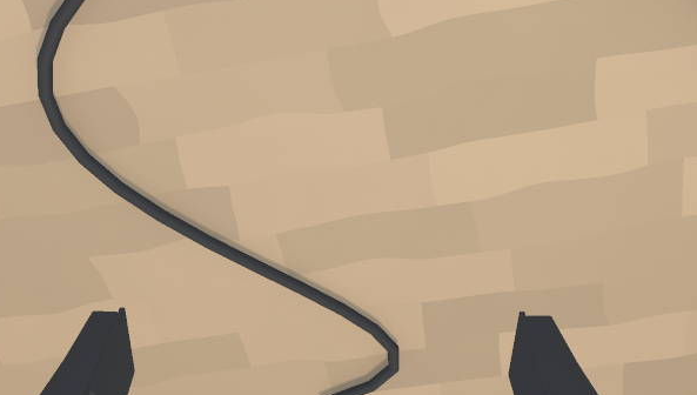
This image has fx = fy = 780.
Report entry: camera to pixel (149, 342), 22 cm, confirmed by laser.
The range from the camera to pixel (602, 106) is 18.1 cm.
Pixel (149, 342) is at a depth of 22 cm.
